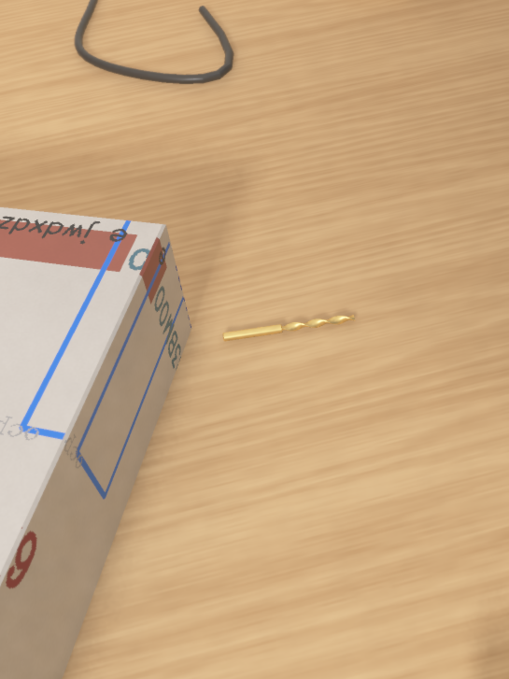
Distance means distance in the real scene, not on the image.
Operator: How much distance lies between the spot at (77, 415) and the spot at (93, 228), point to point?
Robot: roughly 67 millimeters
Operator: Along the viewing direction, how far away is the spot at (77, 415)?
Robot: The camera is 155 millimeters from the spot at (77, 415).
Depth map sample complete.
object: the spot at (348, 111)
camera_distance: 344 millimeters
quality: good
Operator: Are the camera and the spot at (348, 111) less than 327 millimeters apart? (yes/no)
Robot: No
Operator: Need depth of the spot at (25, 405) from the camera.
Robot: Depth: 172 millimeters.
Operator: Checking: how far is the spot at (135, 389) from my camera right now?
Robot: Depth: 209 millimeters.
